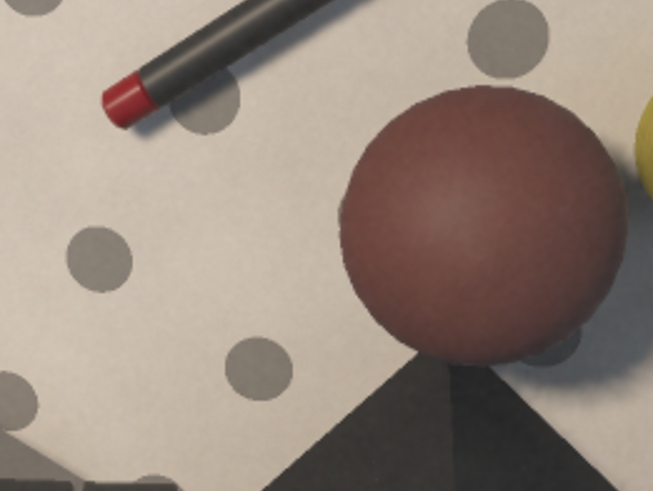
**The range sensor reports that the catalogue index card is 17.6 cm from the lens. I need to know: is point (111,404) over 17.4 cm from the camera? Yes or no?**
Yes

